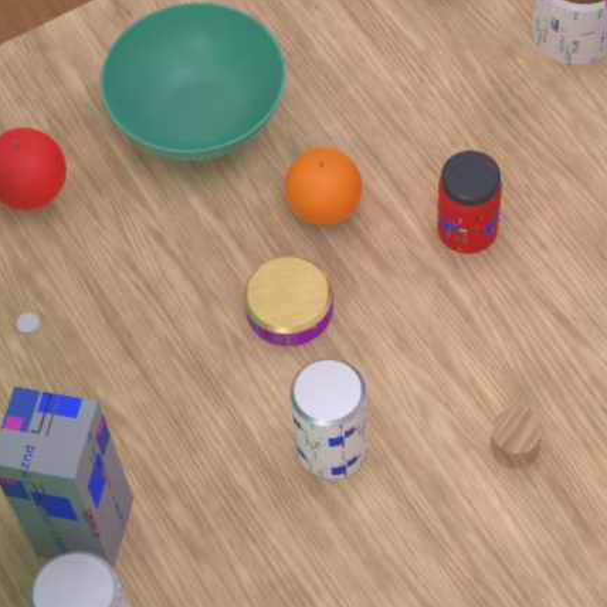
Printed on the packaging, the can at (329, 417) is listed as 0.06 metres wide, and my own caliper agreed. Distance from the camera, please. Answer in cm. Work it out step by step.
Actual span ~ 6.0 cm (as stated)
Opposite edges: (293, 422), (367, 415)
Span in pixels = sqrt((367 - 293)**2 + (422 - 415)**2) = 74 px
Focal length ~ 1680 px
Distance = focal length * actual span / span in pixels = 1680 * 6.0 / 74 = 136.2 cm
